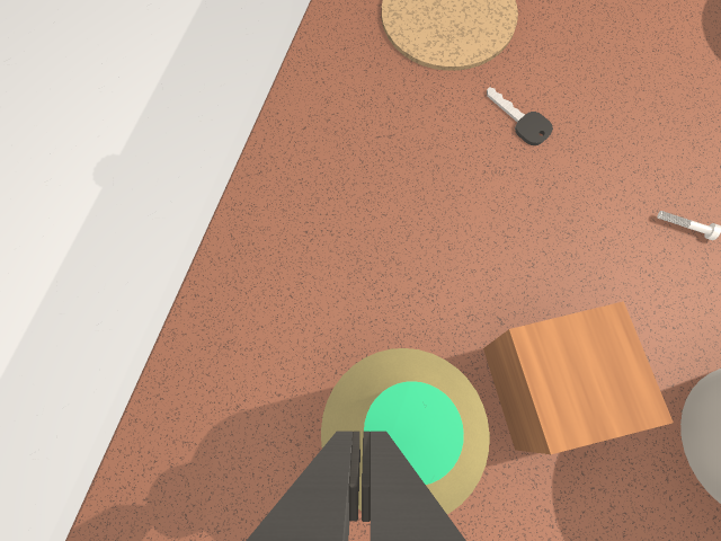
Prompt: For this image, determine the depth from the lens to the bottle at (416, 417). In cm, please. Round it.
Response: 15 cm

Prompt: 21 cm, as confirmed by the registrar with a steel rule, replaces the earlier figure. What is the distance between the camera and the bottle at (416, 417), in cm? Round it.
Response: 21 cm

